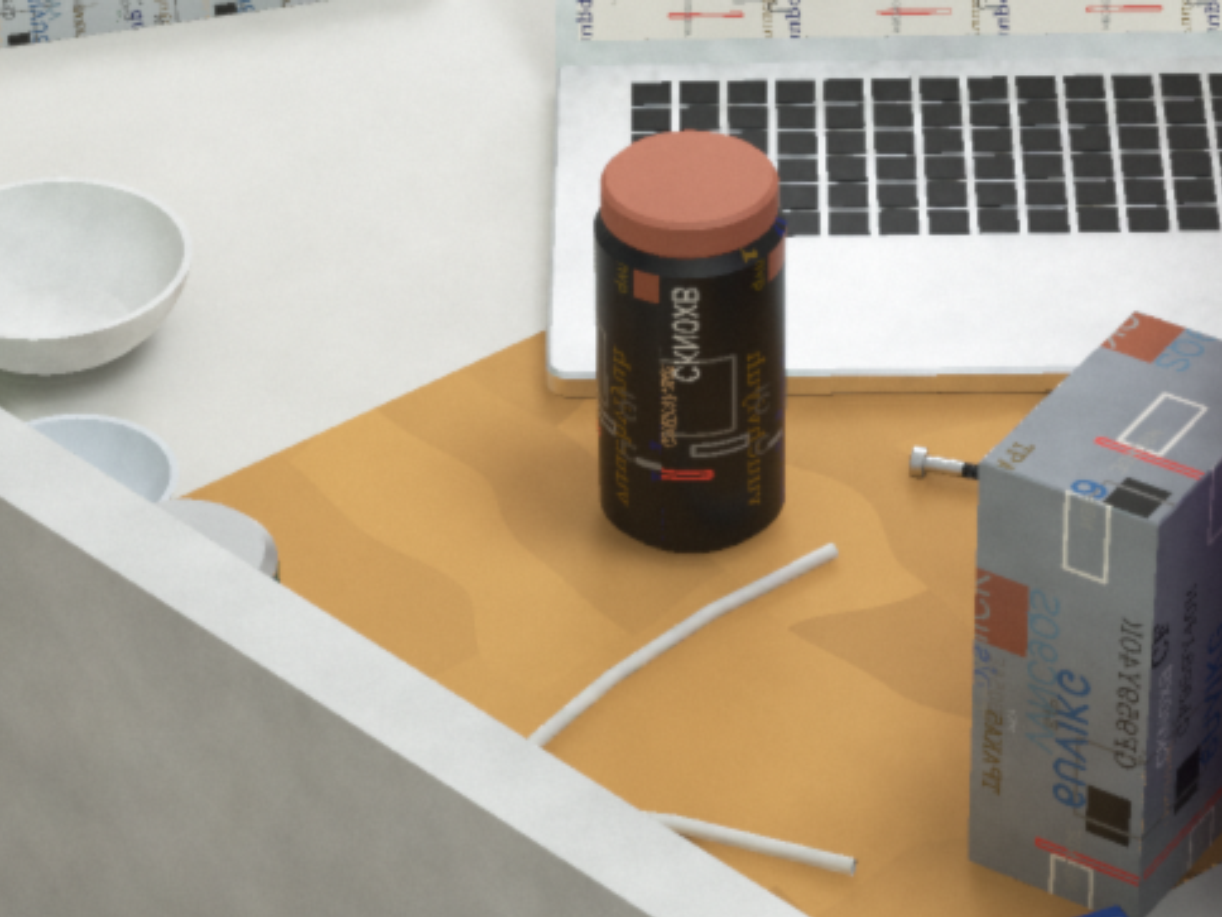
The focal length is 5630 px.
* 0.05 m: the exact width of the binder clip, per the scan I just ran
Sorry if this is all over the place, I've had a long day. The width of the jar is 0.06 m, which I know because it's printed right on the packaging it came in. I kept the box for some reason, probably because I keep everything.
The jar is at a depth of 1.79 m.
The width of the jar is 0.06 m.
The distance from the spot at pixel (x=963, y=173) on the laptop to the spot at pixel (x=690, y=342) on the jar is 0.25 m.
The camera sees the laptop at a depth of 2 m.
